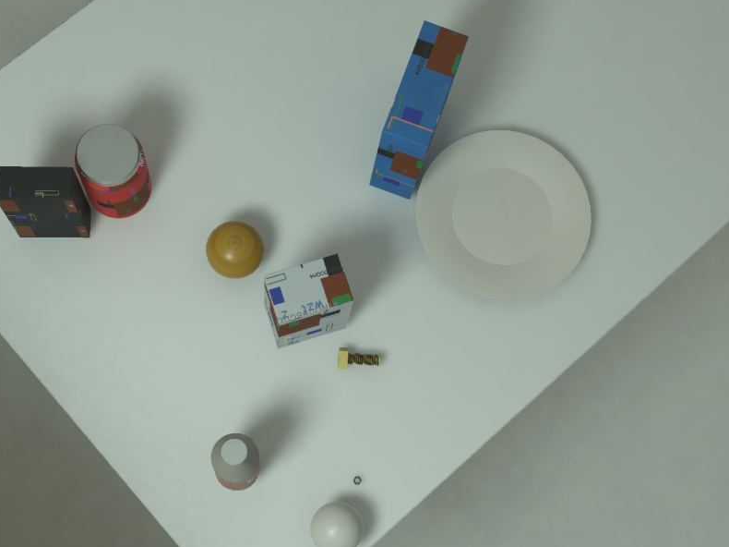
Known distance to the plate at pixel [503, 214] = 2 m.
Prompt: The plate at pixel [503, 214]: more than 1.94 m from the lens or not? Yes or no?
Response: Yes

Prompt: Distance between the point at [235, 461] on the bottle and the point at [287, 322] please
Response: Around 0.2 m

